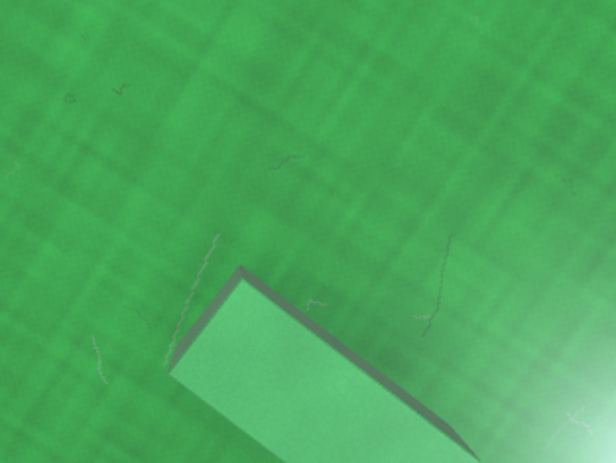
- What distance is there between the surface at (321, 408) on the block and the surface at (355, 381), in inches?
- 0.4 in.
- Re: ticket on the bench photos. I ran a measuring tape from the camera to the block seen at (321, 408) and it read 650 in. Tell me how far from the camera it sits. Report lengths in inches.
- It looks closer to 8.3 in, so I'd double-check that 650 in.
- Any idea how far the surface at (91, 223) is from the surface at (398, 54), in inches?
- 3.8 in.
